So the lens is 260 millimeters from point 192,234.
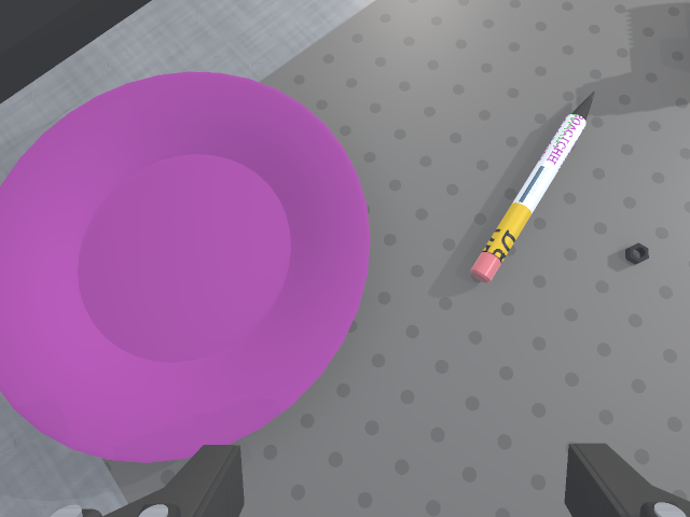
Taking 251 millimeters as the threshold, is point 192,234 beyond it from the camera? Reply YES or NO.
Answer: YES
